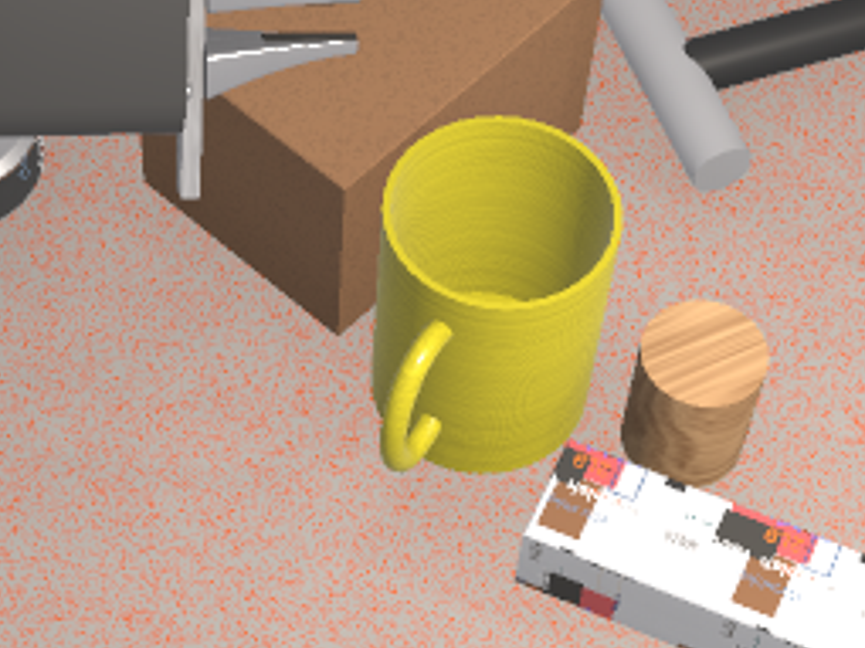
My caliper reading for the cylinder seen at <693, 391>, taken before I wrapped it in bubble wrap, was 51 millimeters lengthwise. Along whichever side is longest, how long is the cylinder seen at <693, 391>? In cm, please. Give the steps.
Real span = 5.1 cm (given)
There's nothing to calculate: the length is 5.1 cm.
